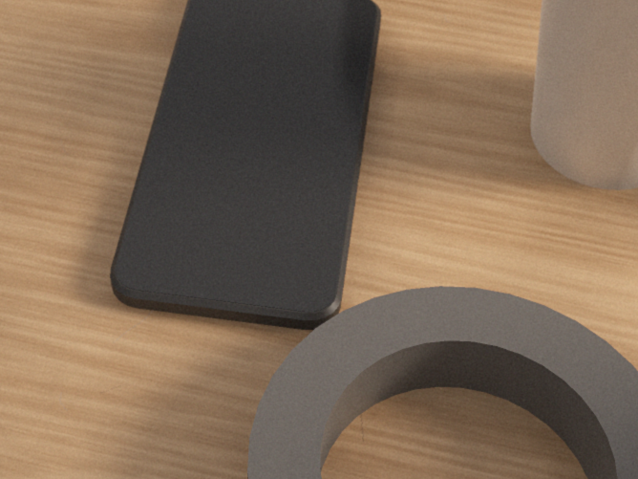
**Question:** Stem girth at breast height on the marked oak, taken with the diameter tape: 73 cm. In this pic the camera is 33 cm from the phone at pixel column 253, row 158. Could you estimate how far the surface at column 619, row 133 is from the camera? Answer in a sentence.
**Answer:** In camera coordinates, the surface at column 619, row 133 has a depth of 31.7 cm.

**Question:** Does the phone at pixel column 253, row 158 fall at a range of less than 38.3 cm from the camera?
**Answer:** yes

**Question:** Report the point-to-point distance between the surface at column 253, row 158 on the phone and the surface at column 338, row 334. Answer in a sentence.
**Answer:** As the crow flies, the surface at column 253, row 158 on the phone to the surface at column 338, row 334 is 6.7 cm.

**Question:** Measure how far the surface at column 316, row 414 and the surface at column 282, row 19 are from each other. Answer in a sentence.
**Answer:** The segment joining the surface at column 316, row 414 and the surface at column 282, row 19 has a length of 13.7 cm.

